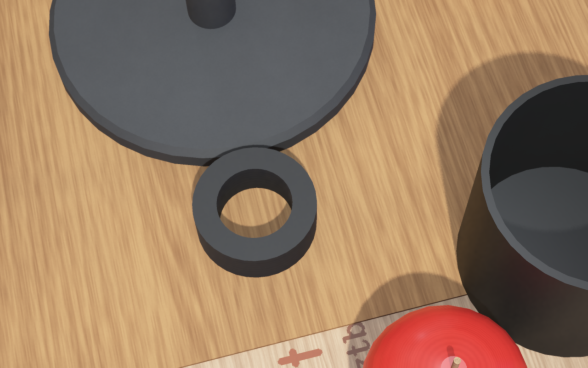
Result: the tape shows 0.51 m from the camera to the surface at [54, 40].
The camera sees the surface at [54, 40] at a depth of 0.51 m.
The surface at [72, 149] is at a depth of 0.5 m.
